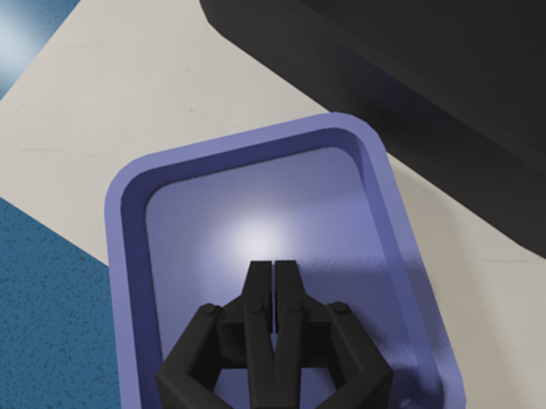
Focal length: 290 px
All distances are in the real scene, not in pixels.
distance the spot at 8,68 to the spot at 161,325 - 18.8 centimetres
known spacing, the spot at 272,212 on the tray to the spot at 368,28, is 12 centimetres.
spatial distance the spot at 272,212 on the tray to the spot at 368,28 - 12 centimetres
